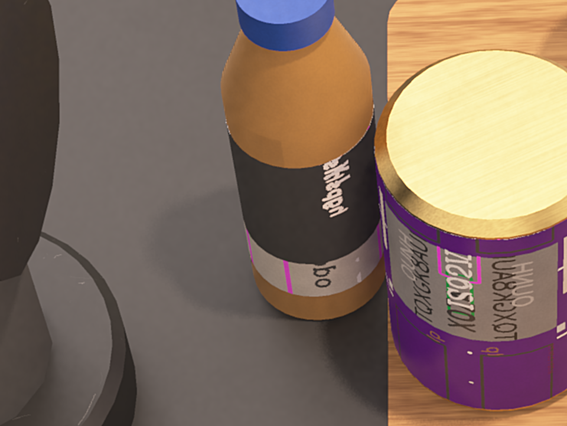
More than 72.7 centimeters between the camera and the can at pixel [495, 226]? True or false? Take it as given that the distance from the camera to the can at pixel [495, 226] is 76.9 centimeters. true
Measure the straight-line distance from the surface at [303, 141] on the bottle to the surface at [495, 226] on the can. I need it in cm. 7.9 centimeters
